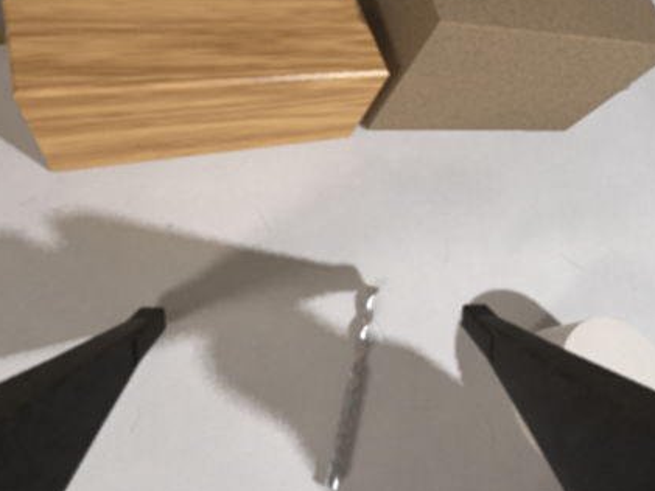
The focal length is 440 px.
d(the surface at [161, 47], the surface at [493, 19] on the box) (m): 0.11
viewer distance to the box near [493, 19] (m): 0.15
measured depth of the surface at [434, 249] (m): 0.19
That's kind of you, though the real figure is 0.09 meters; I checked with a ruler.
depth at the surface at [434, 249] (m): 0.09
